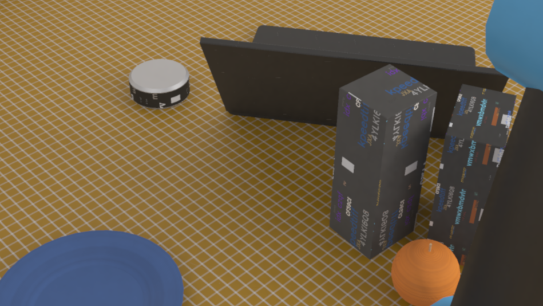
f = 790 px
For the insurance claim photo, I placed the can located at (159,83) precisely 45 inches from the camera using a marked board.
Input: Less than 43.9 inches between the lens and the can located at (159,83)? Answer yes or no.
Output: No
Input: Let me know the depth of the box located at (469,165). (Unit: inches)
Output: 33.2 inches
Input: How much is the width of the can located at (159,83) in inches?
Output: 3.4 inches
